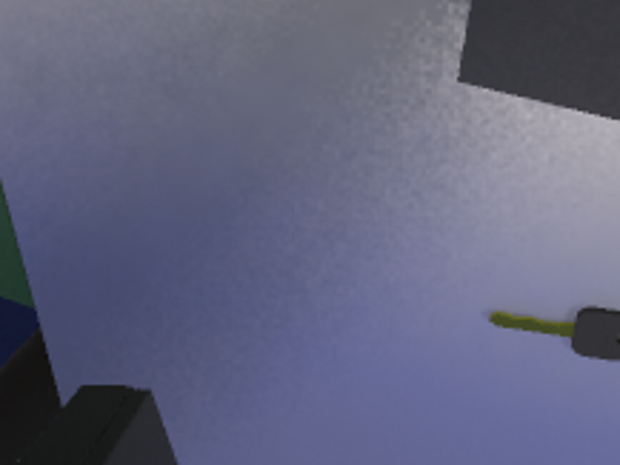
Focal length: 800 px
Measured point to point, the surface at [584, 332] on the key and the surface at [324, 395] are 112 mm apart.
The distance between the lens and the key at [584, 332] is 272 mm.
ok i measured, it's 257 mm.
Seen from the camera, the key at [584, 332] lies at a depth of 257 mm.
